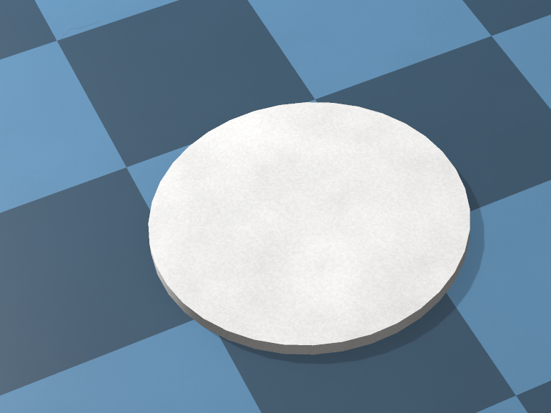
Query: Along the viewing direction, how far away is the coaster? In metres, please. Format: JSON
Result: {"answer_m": 0.454}
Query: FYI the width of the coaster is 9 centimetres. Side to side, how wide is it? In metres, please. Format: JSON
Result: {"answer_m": 0.09}
